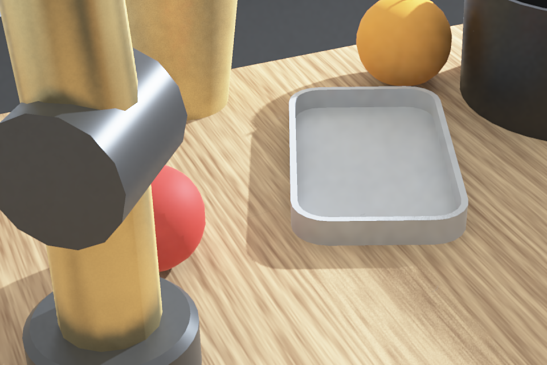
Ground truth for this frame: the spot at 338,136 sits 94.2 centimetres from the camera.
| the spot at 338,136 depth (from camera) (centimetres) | 94.2 |
